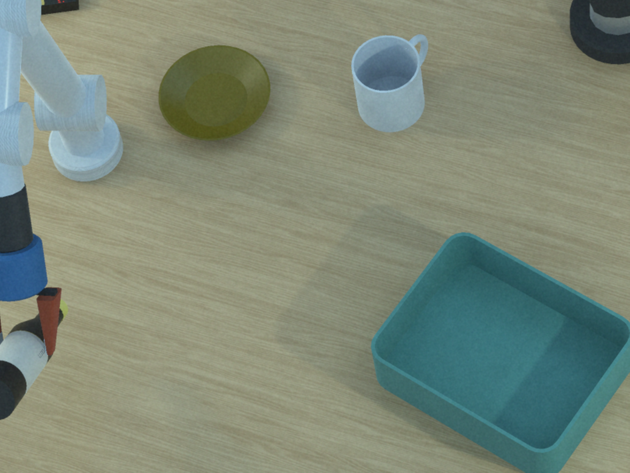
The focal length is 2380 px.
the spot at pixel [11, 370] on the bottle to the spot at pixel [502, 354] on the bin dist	0.63 m
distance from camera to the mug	3.24 m
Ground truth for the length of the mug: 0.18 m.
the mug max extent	0.18 m
